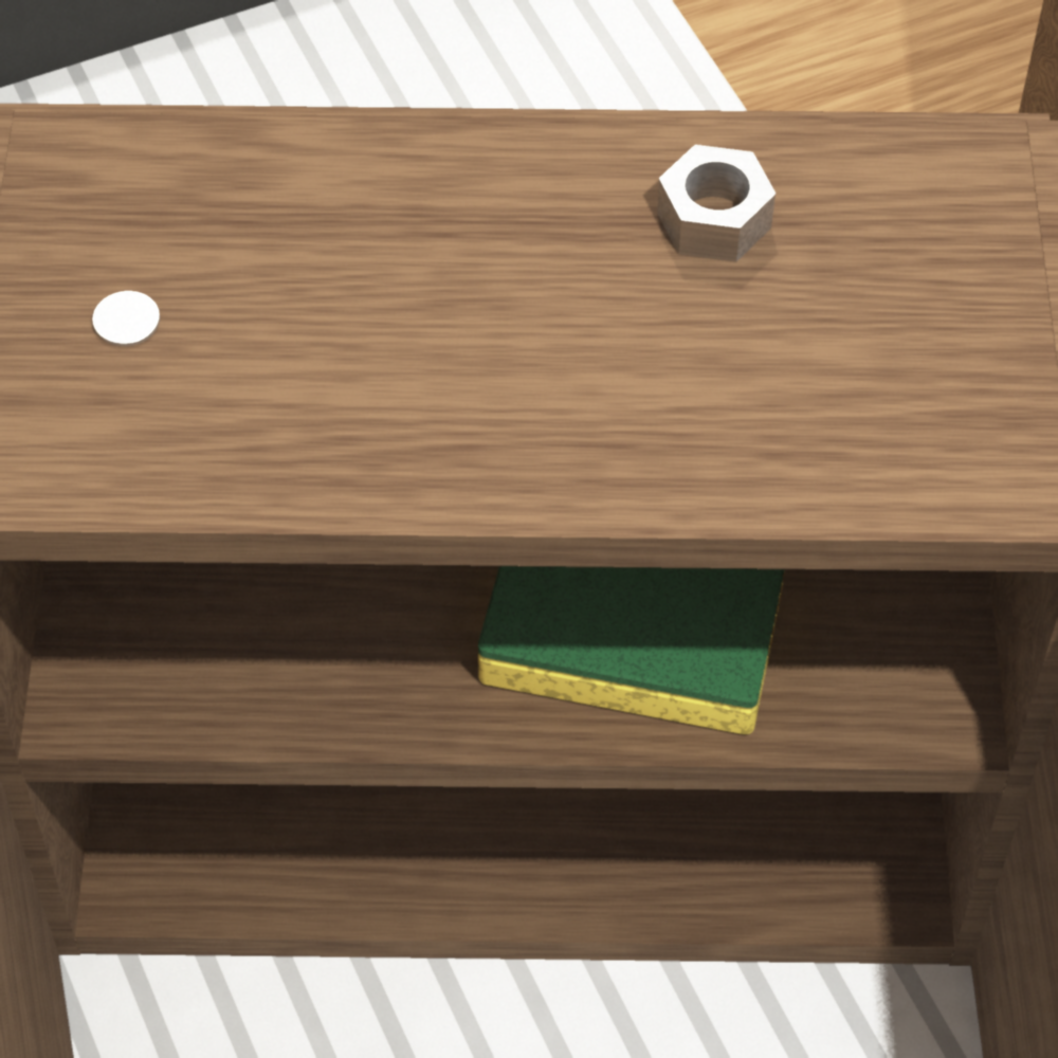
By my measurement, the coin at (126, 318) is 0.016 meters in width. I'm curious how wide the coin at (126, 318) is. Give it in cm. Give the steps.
Real size = 1.6 cm (from the question)
Answer: 1.6 cm
